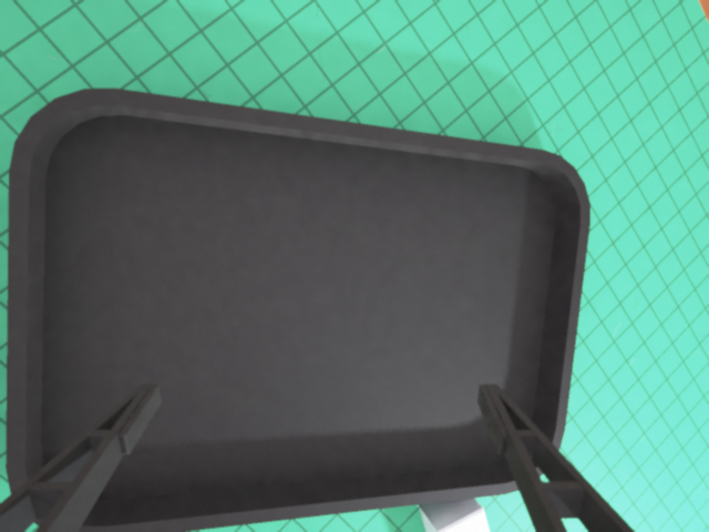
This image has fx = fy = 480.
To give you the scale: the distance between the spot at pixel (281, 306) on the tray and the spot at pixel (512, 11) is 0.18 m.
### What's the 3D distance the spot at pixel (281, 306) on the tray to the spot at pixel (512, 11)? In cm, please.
18

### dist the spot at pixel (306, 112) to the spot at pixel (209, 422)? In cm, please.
14.2

